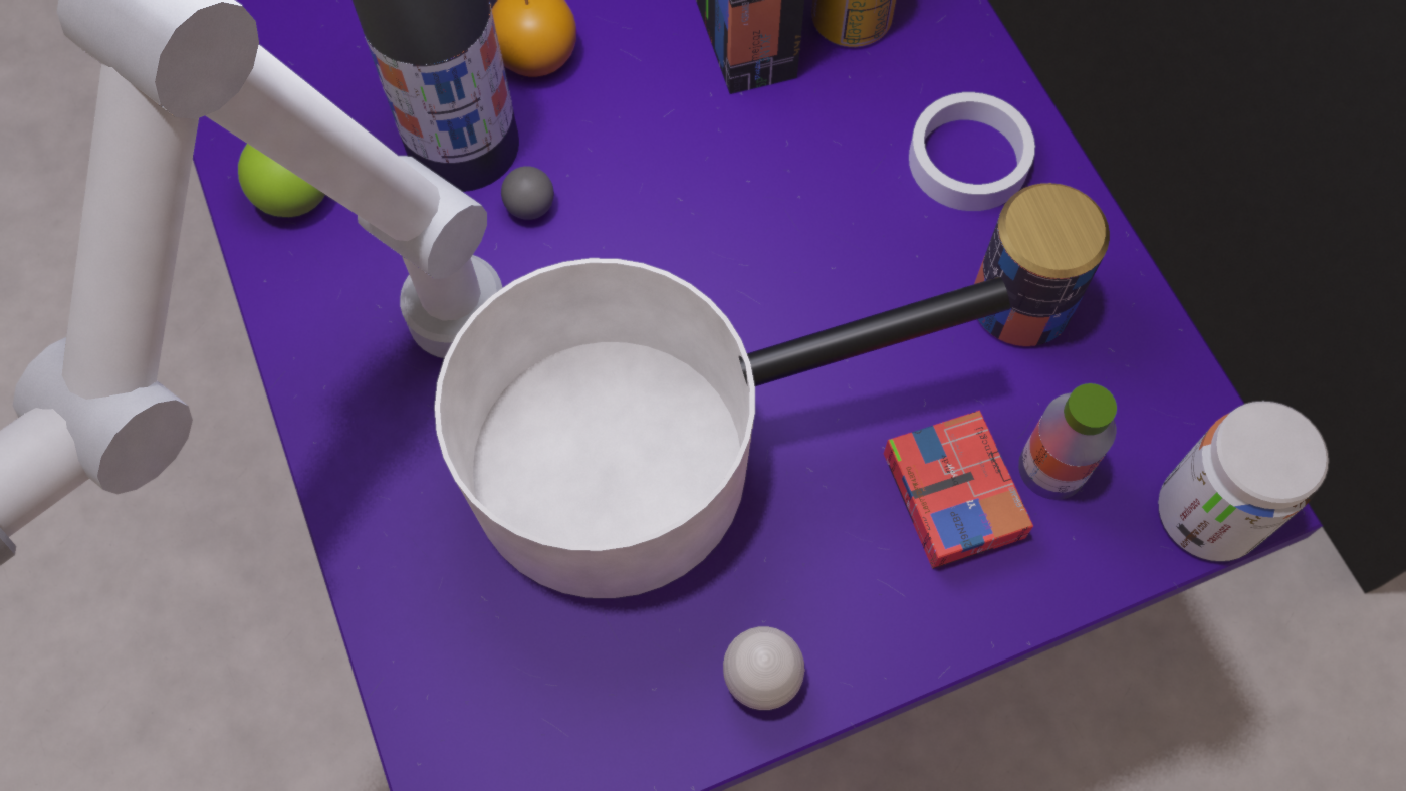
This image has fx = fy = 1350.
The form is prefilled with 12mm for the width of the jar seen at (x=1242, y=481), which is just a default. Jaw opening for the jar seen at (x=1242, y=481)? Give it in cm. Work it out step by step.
Distance from the camera ≈ 84.1 cm
Edge pixels: (1200, 438), (1284, 522)
Apparent size = √((1284 − 1200)² + (522 − 438)²) = 119 px
Physical size = distance from the camera × apparent size ÷ focal length = 84.1 × 119 ÷ 1350 = 7.4 cm
